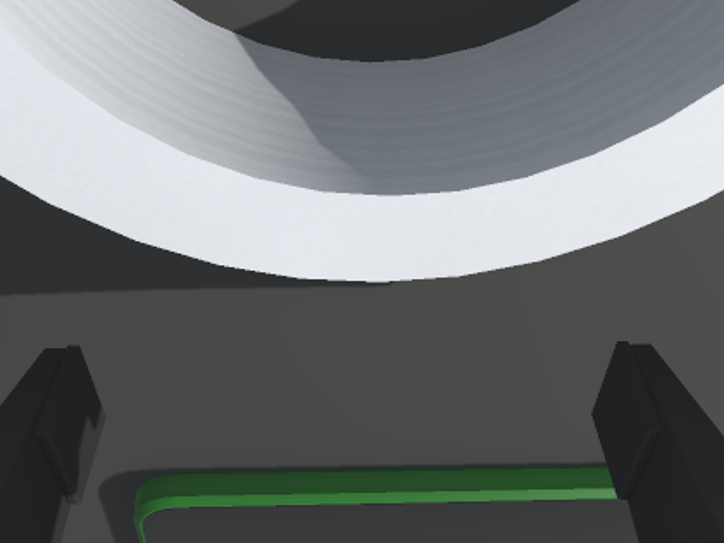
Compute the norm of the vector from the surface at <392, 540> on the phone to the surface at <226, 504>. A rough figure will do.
4 centimetres
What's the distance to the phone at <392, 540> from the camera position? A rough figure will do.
17 centimetres
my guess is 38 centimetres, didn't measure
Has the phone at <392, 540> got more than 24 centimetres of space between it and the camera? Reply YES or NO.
NO
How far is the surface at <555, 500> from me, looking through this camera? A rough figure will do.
16 centimetres
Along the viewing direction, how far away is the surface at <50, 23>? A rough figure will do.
6 centimetres
